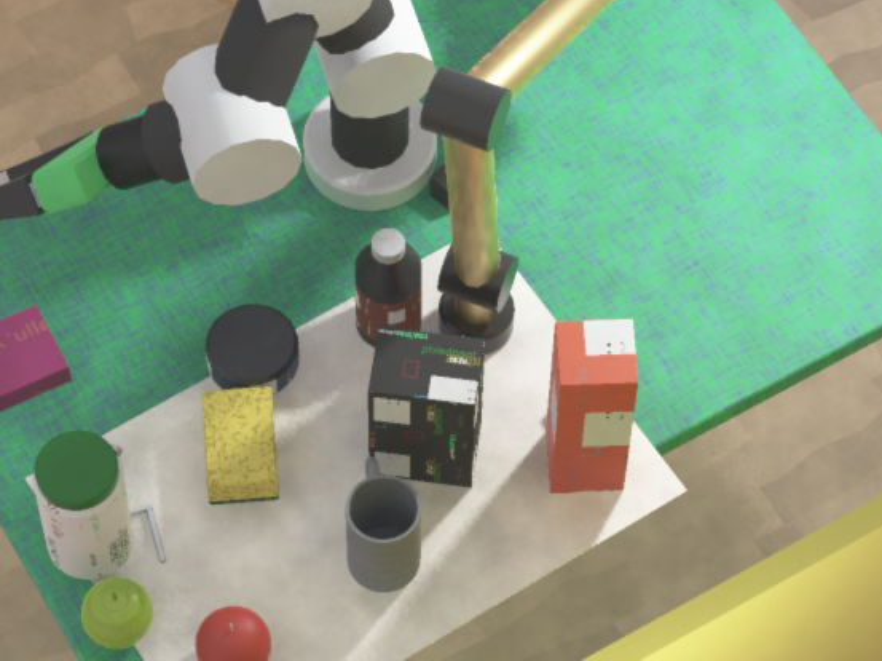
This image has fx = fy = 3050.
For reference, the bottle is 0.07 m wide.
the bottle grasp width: 0.07 m
